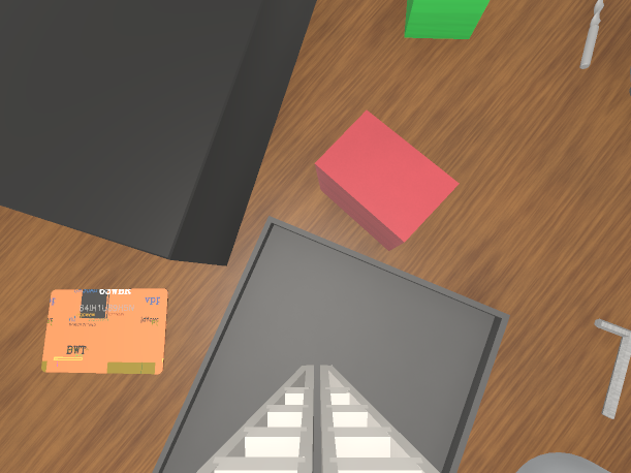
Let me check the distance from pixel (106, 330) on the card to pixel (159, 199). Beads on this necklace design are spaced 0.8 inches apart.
About 4.7 inches

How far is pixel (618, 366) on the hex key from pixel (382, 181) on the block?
About 6.6 inches

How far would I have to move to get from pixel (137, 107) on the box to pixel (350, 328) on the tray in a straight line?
About 6.5 inches

